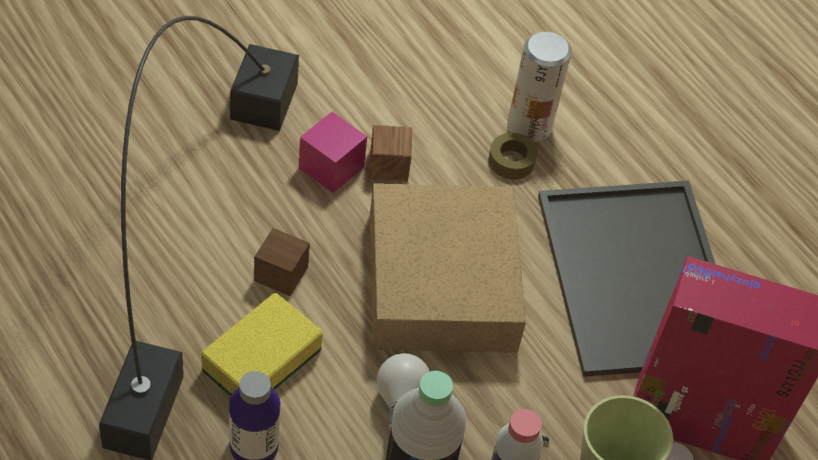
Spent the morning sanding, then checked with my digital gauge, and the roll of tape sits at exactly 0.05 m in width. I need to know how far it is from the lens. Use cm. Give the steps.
Real size ≈ 5.0 cm, as given
Endpoints: (490, 150), (535, 161)
Size in the image = √((535 − 490)² + (161 − 150)²) = 46 px
Focal length ≈ 1560 px
Depth = focal length × real size ÷ size in the image = 1560 × 5.0 ÷ 46 = 169.6 cm
